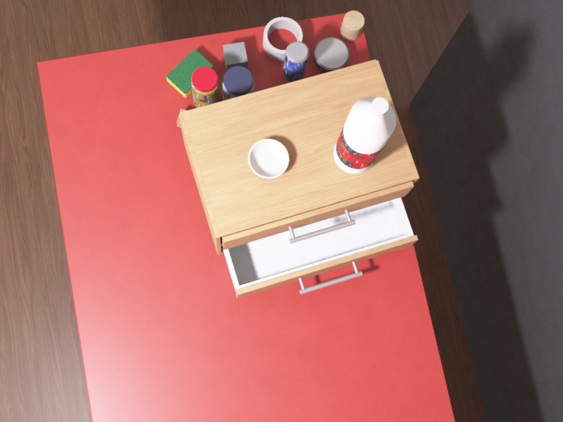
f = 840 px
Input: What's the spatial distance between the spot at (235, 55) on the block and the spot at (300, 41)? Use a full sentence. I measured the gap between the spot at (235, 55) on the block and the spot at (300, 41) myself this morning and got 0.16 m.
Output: As the crow flies, the spot at (235, 55) on the block to the spot at (300, 41) is 0.16 m.
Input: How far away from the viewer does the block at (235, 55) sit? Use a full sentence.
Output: Measured from the camera, the block at (235, 55) is 1.99 m away.
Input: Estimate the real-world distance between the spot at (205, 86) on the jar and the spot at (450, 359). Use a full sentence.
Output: The segment joining the spot at (205, 86) on the jar and the spot at (450, 359) has a length of 1.44 m.
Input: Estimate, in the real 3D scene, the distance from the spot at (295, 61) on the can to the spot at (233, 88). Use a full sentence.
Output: The distance from the spot at (295, 61) on the can to the spot at (233, 88) is 0.16 m.
